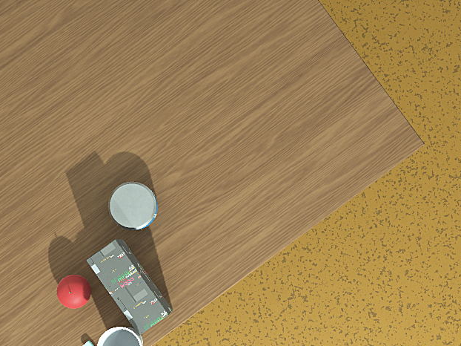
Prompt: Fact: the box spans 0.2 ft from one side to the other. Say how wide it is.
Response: 0.2 ft

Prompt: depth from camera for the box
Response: 4 ft

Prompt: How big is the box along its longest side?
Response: 0.5 ft

